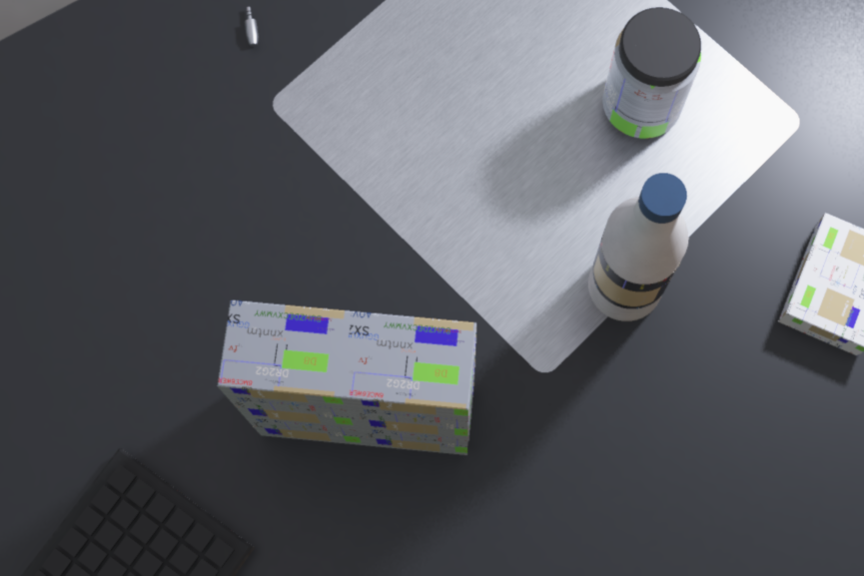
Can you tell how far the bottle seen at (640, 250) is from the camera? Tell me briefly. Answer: Around 96.2 centimeters.
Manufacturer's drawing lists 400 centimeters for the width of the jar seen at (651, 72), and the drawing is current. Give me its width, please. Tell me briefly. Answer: That 400 centimeters doesn't fit this picture. I'd estimate 6.4 centimeters.
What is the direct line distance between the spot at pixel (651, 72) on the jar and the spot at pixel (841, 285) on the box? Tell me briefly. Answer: It's about 23 centimeters.
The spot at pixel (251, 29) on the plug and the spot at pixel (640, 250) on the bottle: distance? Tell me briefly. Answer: They're about 41.9 centimeters apart.
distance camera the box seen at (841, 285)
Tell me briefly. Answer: Its depth is about 109.3 centimeters.
